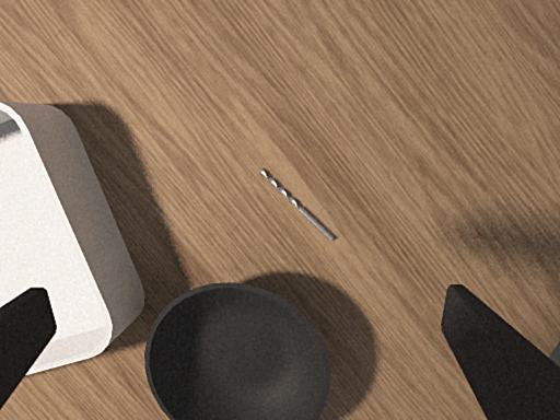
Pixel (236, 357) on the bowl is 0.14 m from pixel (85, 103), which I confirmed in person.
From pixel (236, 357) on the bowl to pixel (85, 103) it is 0.14 m.
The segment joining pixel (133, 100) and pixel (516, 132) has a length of 0.16 m.
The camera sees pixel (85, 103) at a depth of 0.18 m.
